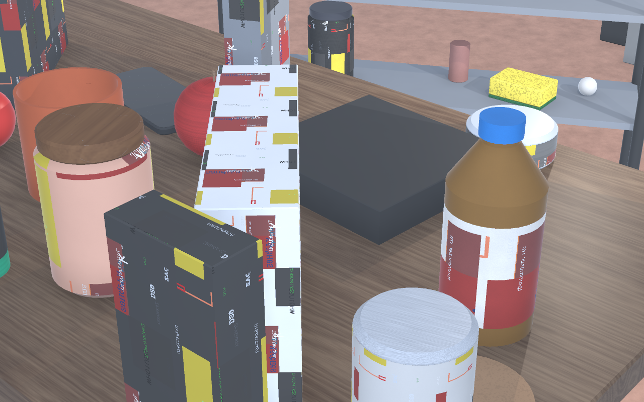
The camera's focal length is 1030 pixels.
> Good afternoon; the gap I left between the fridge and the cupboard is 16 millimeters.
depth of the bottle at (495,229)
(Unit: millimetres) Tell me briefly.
Looks like 669 millimeters.
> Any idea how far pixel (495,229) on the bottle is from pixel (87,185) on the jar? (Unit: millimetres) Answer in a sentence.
That's roughly 282 millimeters.
